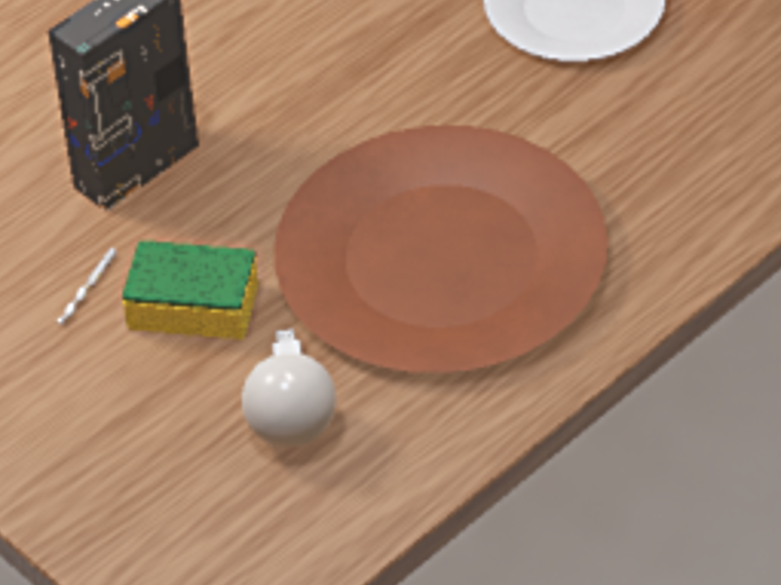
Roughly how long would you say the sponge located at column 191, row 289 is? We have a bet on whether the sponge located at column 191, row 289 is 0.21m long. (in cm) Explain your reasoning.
Depth ≈ 237.1 cm
Endpoints: (127, 284), (252, 294)
Size in pixels = √((252 - 127)² + (294 - 284)²) = 125 px
Focal length ≈ 3260 px
Physical size = depth · size in pixels / focal length = 237.1 · 125 / 3260 = 9.1 cm
